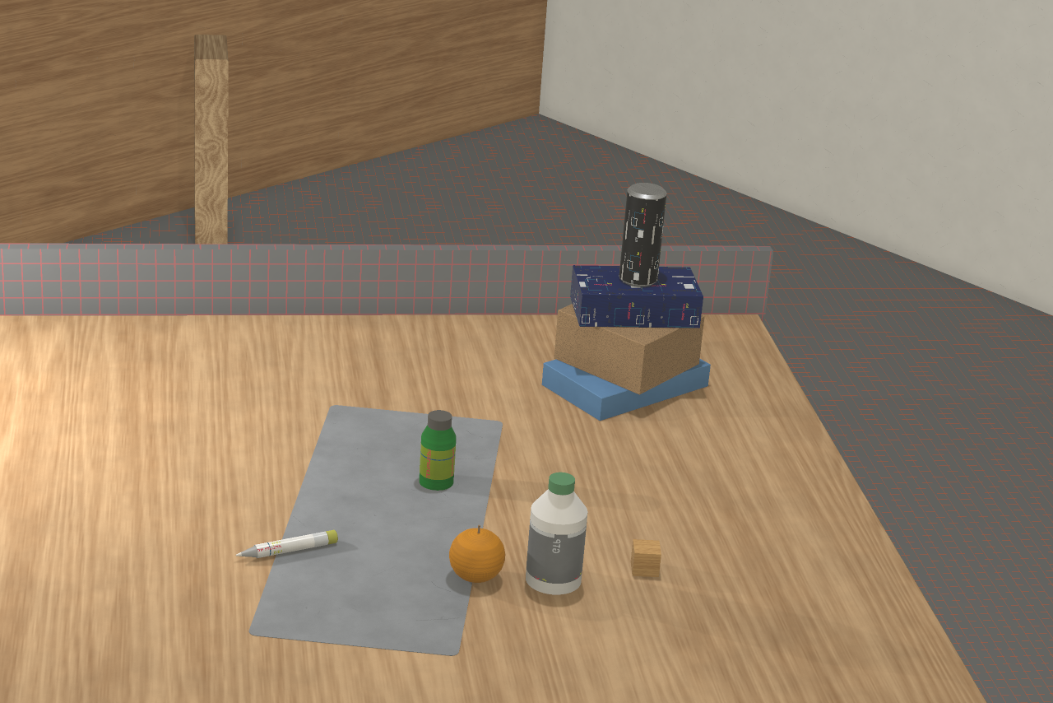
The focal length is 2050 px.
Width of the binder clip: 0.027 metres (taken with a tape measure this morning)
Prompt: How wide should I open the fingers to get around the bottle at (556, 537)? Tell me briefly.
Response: The width across the bottle at (556, 537) works out to 0.07 metres.

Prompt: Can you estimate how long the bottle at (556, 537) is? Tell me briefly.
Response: Along its longest axis, the bottle at (556, 537) measures 0.14 metres.

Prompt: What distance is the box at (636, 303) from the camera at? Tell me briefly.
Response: The box at (636, 303) has a depth from the camera of 2.76 metres.

